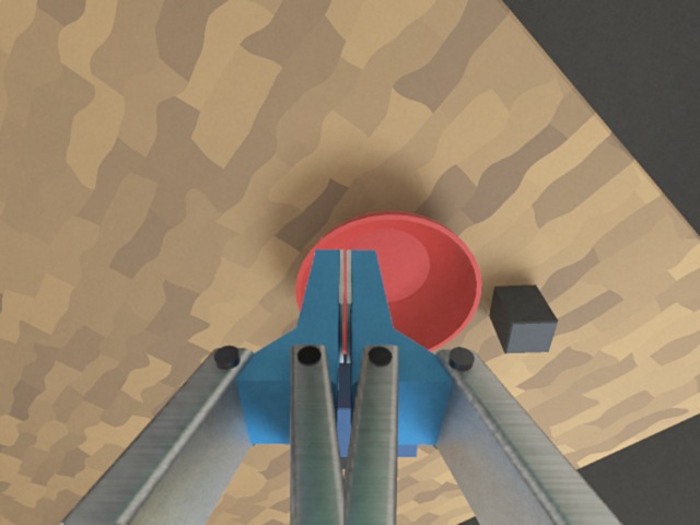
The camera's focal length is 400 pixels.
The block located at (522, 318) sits 25.9 cm from the camera.
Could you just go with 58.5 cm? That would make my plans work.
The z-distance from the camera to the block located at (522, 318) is 25.9 cm.
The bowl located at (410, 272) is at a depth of 28 cm.
